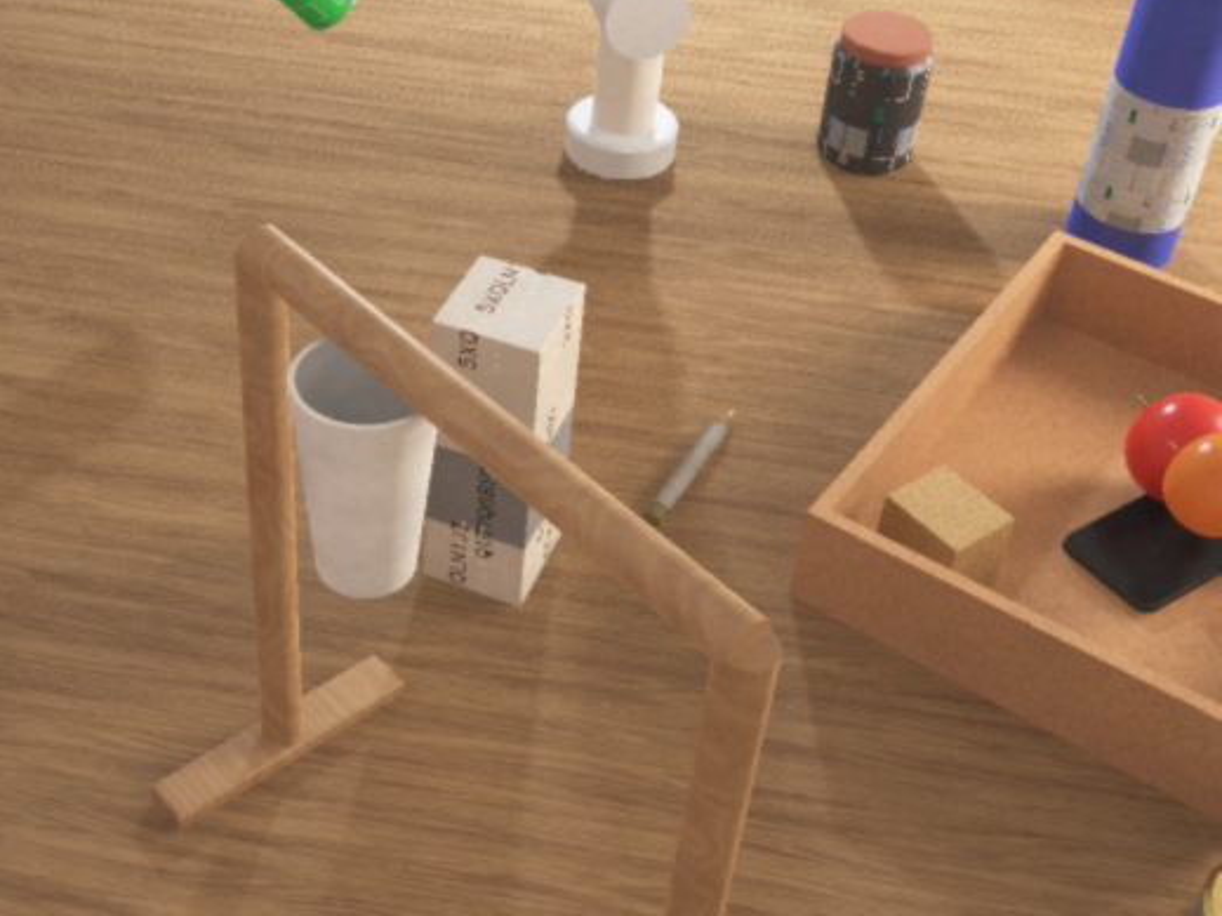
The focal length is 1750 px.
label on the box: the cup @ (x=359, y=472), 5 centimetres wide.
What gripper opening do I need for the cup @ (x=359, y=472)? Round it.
5 centimetres
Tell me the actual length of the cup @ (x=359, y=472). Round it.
approx. 9 centimetres
